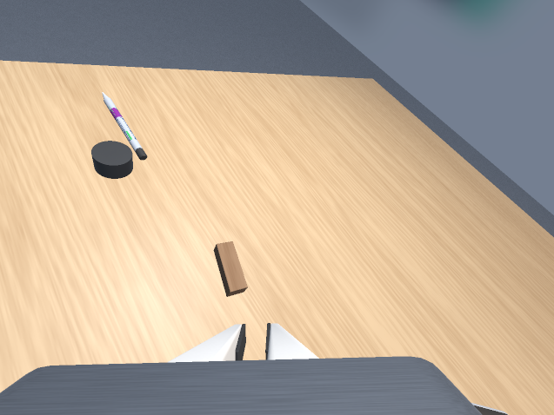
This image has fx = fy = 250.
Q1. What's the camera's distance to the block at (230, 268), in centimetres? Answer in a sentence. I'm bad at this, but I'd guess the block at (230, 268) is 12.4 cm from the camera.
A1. The camera is 24.3 cm from the block at (230, 268).

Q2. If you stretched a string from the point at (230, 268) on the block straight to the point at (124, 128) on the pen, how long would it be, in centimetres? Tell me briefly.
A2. About 21.5 cm apart.

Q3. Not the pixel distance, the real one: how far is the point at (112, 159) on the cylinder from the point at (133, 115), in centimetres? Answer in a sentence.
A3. I'd say 10.7 cm.

